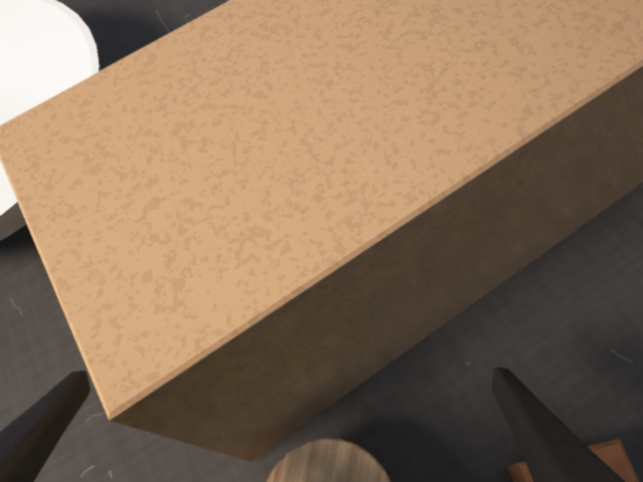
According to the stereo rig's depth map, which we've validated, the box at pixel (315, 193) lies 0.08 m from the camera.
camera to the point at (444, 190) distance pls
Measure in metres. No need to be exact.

Depth: 0.08 m.

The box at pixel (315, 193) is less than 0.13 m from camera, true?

yes

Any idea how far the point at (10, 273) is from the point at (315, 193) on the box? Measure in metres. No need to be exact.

I get 0.14 m.

